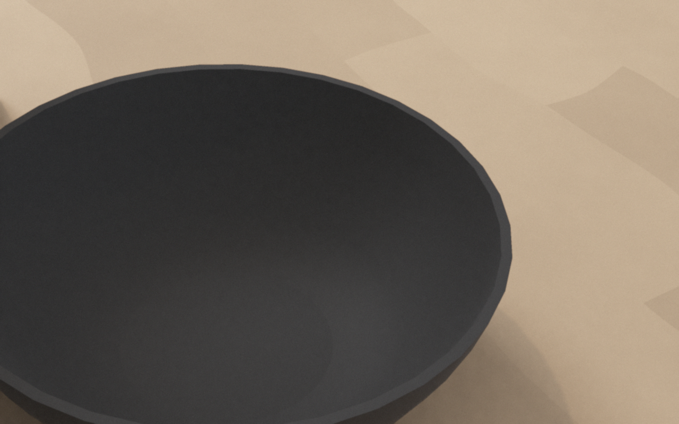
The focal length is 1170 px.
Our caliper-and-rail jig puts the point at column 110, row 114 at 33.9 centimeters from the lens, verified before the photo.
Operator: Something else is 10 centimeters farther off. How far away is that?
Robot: 43.9 centimeters
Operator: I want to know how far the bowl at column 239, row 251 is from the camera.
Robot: approx. 34.8 centimeters
